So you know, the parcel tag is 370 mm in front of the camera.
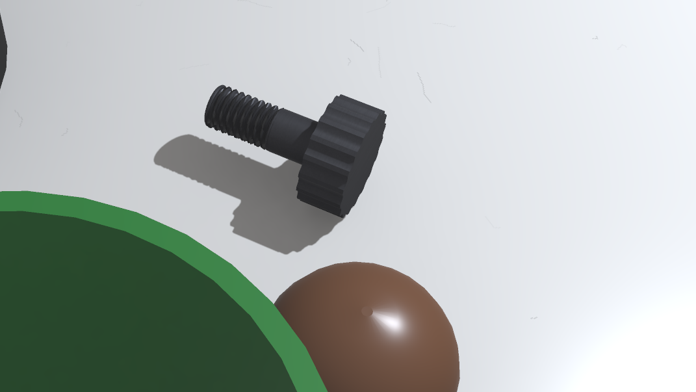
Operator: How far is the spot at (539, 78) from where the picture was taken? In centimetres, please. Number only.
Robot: 30.1
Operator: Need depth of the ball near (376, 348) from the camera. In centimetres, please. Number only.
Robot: 19.3
